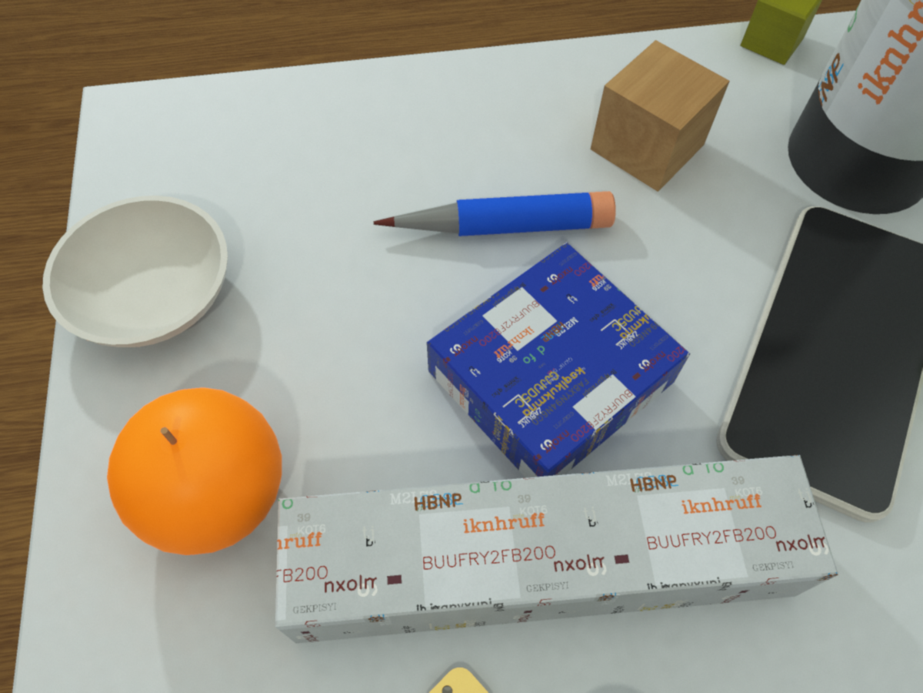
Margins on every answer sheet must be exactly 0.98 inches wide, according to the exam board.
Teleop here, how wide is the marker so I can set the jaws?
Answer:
Somewhere near 0.7 inches.
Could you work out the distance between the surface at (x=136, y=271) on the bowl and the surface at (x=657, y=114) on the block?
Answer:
About 10.3 inches.
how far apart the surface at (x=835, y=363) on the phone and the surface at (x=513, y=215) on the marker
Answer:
Roughly 6.4 inches.
